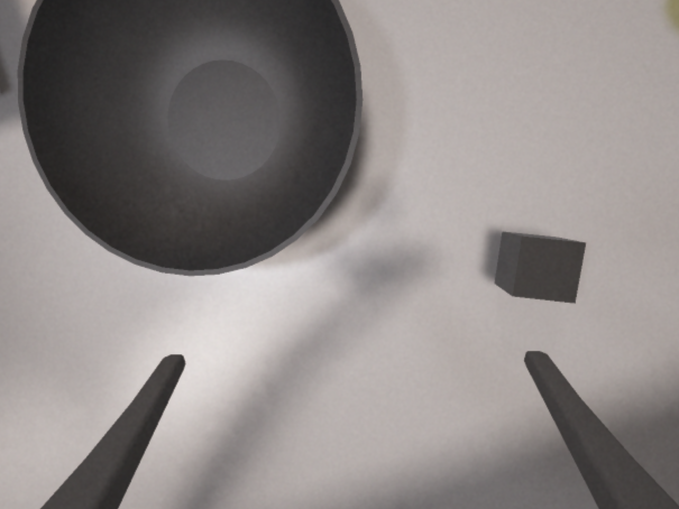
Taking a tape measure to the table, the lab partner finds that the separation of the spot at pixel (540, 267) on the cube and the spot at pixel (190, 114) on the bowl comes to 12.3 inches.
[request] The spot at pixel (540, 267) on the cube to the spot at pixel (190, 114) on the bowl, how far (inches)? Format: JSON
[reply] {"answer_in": 12.3}
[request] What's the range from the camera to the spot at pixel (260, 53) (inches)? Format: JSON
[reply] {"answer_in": 12.6}
